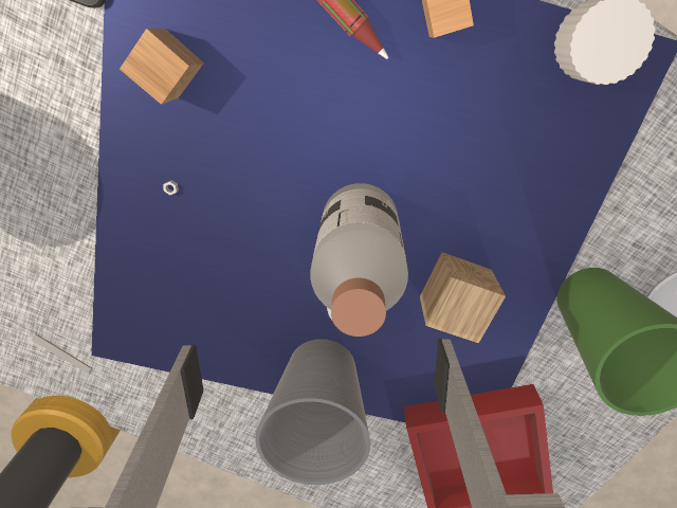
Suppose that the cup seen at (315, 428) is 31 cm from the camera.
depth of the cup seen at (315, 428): 31 cm
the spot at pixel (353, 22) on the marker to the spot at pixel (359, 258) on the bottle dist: 11.4 cm
